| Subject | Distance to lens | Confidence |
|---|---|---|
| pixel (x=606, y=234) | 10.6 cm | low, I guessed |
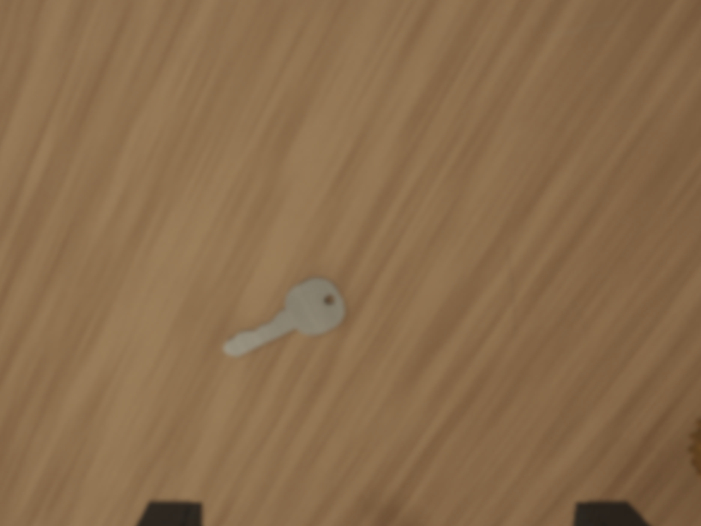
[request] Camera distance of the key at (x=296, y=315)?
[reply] Approximately 23 cm
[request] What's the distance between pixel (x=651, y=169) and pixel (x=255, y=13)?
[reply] Approximately 14 cm
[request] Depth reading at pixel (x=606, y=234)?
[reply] Approximately 23.2 cm
